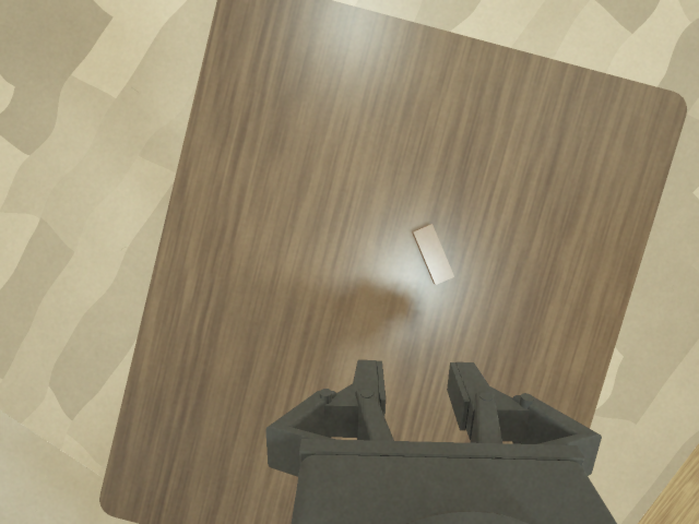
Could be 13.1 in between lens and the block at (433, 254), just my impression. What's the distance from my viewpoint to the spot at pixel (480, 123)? 13.8 in
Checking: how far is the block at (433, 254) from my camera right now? 13.7 in
